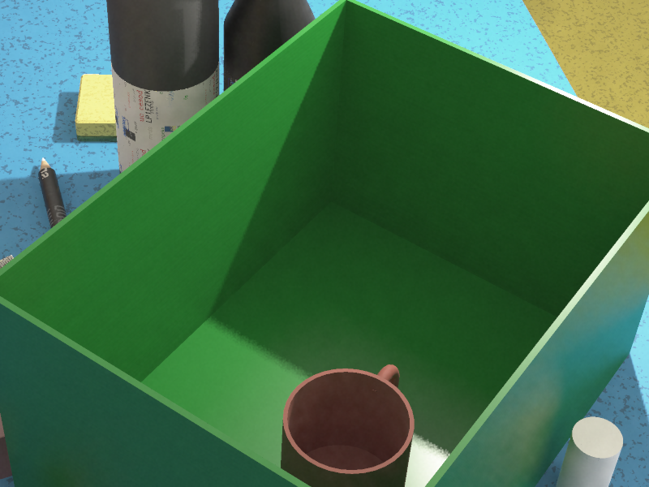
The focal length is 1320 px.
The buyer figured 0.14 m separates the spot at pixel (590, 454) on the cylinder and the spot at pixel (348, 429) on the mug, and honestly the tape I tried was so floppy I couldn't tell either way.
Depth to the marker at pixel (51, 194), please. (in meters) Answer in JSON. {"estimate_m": 1.164}
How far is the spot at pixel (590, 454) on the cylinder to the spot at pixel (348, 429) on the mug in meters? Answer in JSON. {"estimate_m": 0.178}
